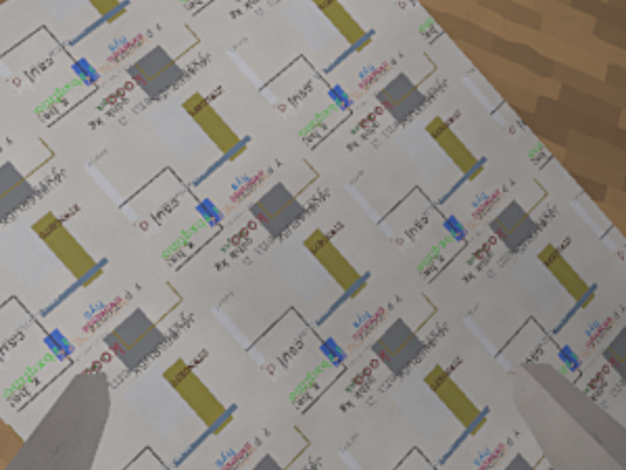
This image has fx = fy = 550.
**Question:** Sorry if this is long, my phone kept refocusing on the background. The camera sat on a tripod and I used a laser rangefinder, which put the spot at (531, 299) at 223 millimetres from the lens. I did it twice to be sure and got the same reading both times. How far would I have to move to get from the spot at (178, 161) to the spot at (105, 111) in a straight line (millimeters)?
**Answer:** 31

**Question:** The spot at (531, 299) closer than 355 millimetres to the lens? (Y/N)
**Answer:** Y

